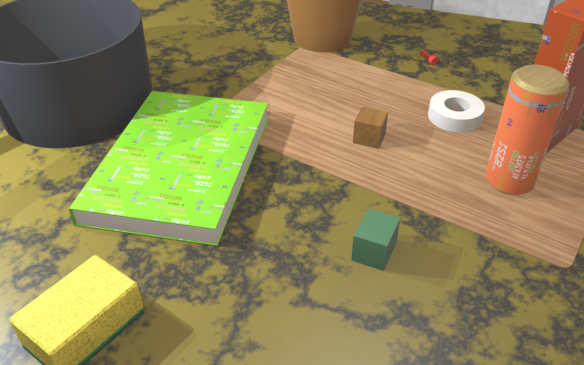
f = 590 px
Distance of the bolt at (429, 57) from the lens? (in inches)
~33.7 inches
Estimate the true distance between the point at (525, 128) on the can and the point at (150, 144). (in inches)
~15.9 inches
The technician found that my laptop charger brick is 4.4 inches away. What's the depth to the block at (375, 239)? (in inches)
~21.6 inches
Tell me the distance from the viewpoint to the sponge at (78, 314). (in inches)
~18.9 inches
